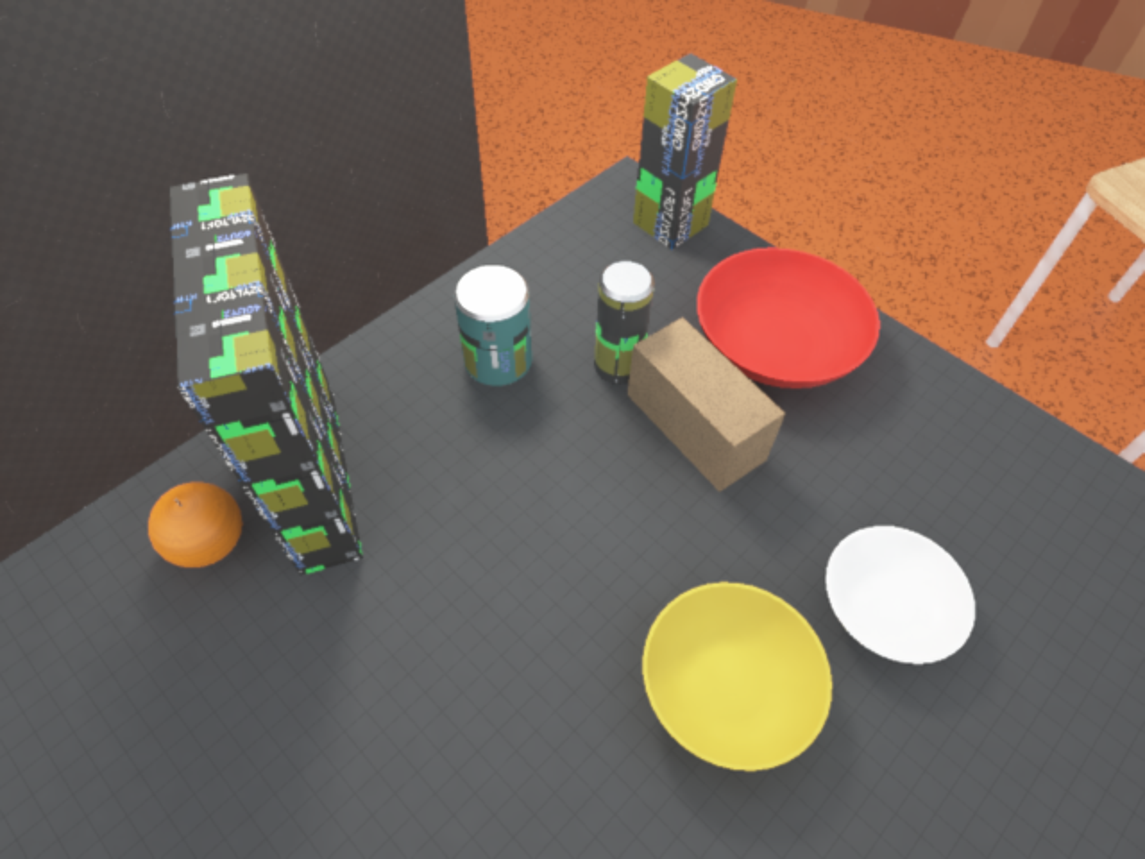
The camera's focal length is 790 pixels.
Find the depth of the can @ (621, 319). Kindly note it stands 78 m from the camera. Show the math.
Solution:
78 m can't be right, so I'll go by the picture.
Actual size ≈ 4.9 cm
Opposite edges: (598, 320), (648, 326)
Size in the image = sqrt((648 - 598)^2 + (326 - 320)^2) = 50 px
Depth = focal length * actual size / size in the image = 790 * 4.9 / 50 = 77.4 cm
